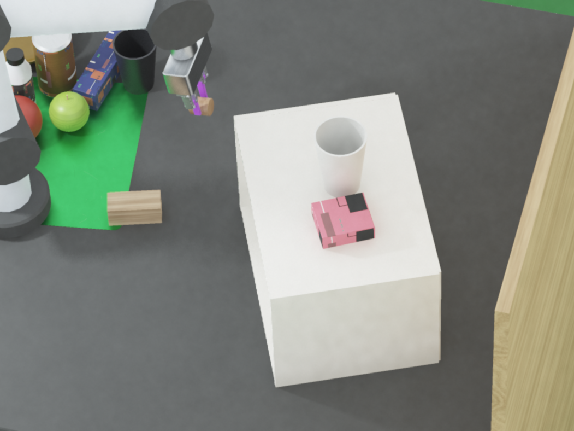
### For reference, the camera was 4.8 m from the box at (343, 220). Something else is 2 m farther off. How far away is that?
6.8 m

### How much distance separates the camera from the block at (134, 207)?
5.11 m

